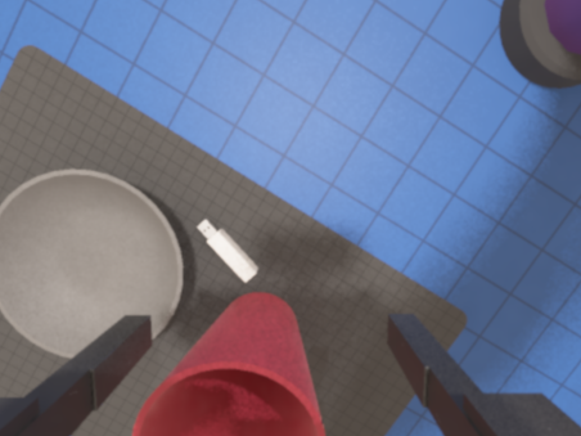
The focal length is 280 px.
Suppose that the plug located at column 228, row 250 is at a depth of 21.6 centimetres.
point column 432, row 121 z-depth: 21.1 centimetres
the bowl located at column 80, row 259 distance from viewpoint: 23 centimetres
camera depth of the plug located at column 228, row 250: 21.6 centimetres
